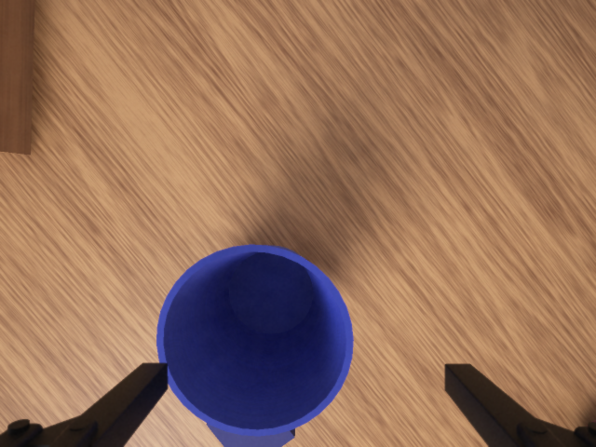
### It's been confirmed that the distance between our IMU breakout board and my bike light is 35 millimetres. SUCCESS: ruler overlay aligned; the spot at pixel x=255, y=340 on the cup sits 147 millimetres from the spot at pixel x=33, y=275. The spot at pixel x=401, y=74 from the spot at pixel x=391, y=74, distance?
~6 millimetres

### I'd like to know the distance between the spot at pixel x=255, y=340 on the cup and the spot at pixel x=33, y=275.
147 millimetres

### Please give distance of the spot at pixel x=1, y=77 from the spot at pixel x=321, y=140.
~180 millimetres

